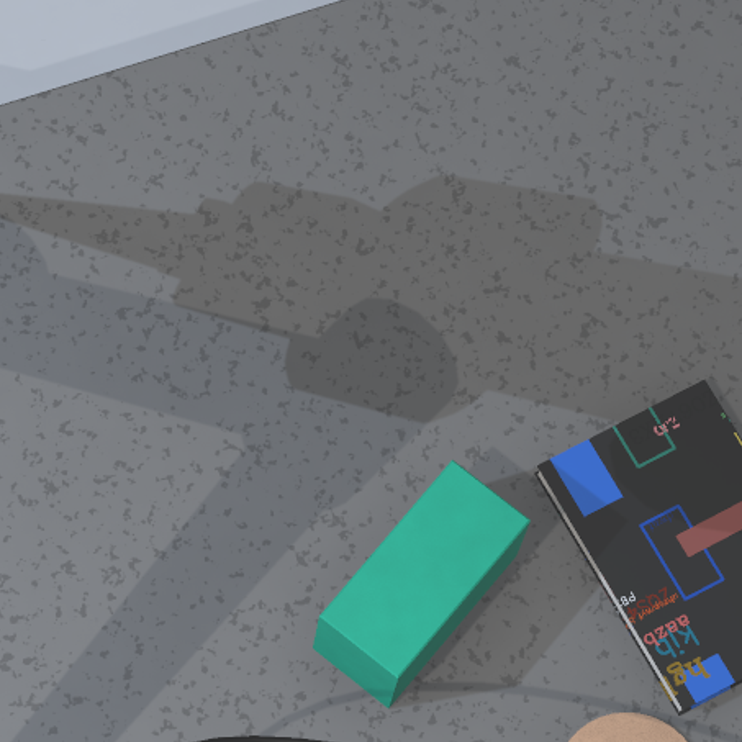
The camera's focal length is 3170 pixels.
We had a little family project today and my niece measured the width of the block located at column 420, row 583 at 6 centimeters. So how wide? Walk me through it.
Physical size: about 6.0 cm (your figure)
So the width is 6.0 cm.
